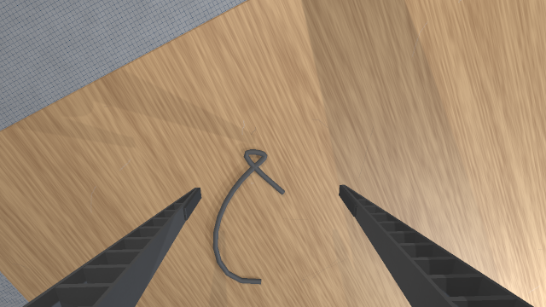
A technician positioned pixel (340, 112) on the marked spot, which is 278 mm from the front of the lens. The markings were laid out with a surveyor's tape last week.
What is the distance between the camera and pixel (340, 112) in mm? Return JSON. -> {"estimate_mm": 278}
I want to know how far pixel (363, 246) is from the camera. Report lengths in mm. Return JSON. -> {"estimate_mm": 323}
